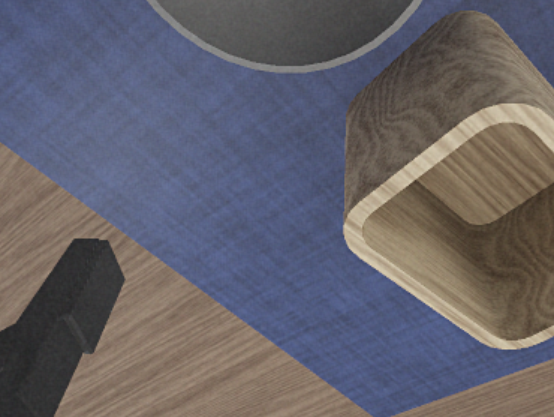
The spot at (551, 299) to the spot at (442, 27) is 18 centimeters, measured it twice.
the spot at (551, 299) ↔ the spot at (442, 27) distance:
18 centimeters
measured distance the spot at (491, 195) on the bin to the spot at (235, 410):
40 centimeters
